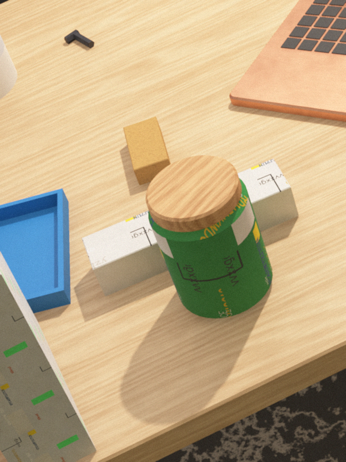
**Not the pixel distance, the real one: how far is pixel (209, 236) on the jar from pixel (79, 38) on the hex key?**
49.3 centimeters.

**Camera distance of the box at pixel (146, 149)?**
111.9 centimeters.

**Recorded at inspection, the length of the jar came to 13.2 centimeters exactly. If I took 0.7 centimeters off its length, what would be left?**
12.5 centimeters.

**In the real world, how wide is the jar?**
7.9 centimeters.

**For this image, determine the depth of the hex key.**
130.5 centimeters.

